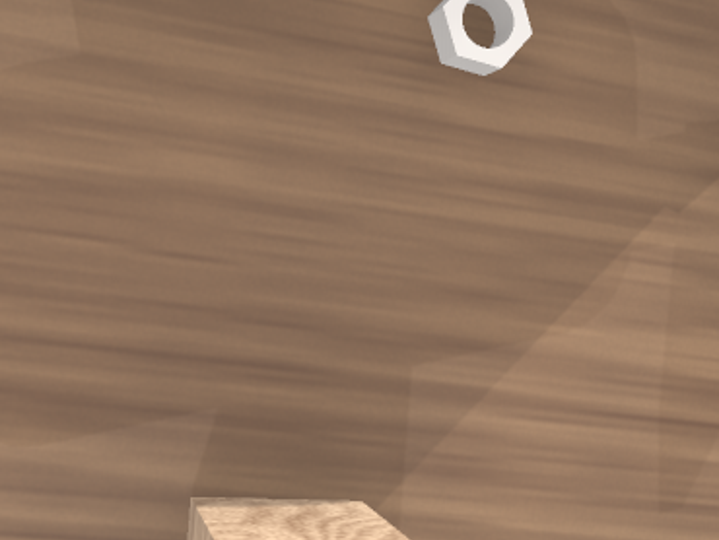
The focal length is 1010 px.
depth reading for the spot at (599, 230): 7 in
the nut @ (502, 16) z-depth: 6 in
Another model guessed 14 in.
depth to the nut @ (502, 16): 6 in
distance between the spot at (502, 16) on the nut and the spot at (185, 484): 3 in
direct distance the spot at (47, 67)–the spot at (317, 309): 2 in
